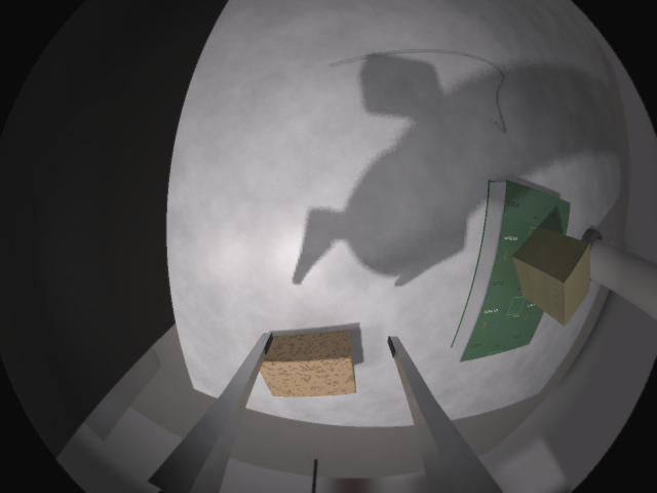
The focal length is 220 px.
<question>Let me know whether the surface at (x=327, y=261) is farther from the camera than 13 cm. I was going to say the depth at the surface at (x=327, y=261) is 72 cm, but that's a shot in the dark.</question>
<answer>Yep</answer>
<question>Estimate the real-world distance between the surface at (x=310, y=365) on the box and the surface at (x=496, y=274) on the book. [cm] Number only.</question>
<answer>18</answer>
